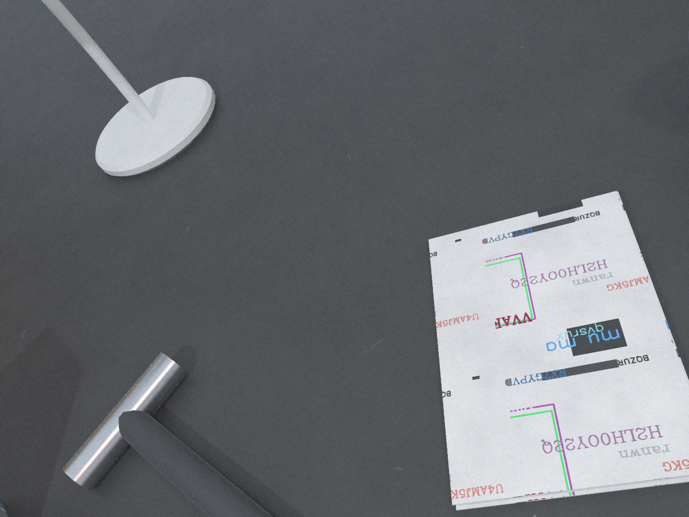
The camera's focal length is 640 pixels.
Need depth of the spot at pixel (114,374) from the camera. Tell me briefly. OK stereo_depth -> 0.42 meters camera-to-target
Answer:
Based on your figure, 0.42 meters.
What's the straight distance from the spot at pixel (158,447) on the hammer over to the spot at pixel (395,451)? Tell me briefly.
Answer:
Straight line: 0.129 meters.
